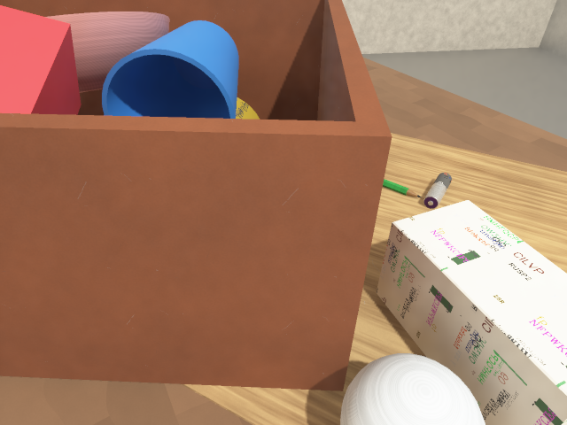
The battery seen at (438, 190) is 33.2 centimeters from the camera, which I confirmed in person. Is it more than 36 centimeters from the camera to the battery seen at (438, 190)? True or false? false
